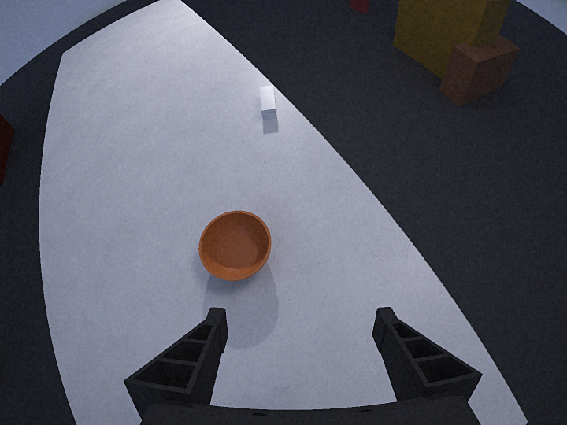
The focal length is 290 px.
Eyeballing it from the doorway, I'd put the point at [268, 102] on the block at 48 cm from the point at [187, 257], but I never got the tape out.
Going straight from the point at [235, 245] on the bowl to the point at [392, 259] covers 18.5 cm.
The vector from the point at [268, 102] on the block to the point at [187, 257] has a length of 25.9 cm.
